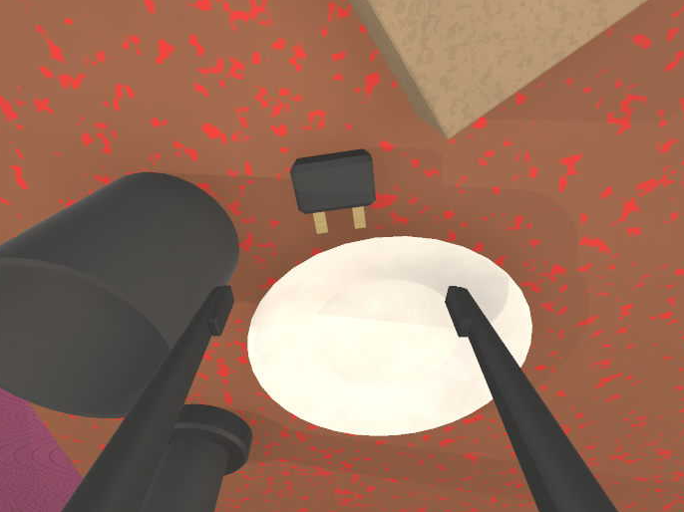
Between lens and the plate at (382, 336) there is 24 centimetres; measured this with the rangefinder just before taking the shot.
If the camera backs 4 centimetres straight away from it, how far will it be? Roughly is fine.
That comes to 28 centimetres.
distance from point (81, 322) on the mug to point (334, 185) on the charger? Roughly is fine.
It comes to 15 centimetres.
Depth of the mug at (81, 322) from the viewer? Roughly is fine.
It's 17 centimetres away.
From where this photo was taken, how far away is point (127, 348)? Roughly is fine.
18 centimetres from the camera.
